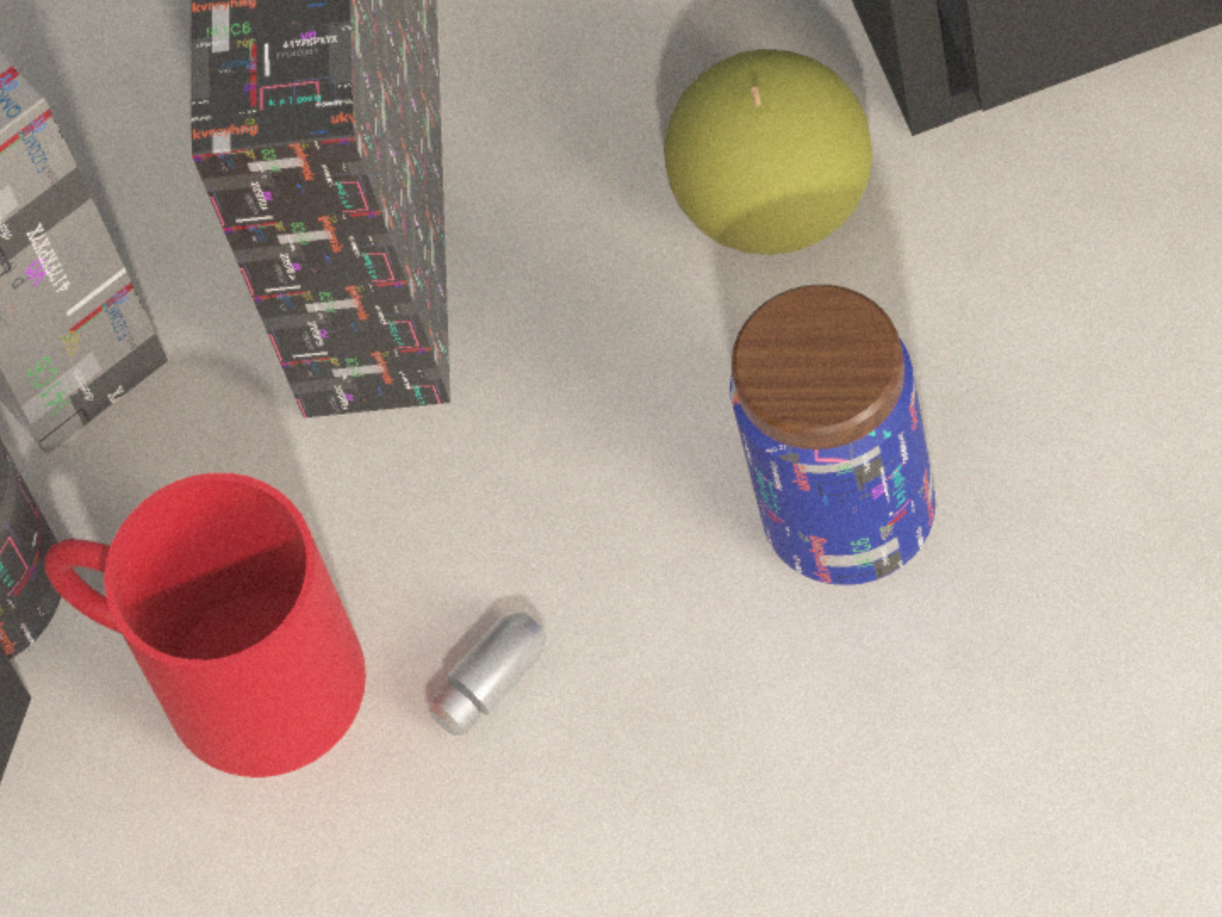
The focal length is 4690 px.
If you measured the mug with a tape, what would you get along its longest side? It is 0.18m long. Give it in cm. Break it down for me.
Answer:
Actual size = 18.0 cm (as stated)
No estimate is needed, so the answer is 18.0 cm.
